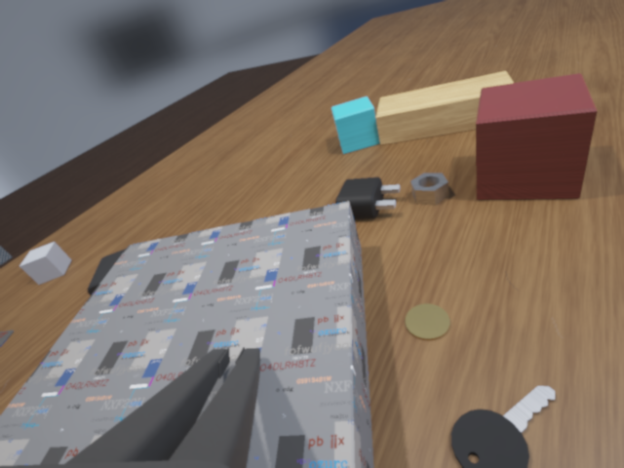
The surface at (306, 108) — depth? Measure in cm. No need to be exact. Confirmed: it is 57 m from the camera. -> That 57 m doesn't fit this picture. I'd estimate 57 cm.
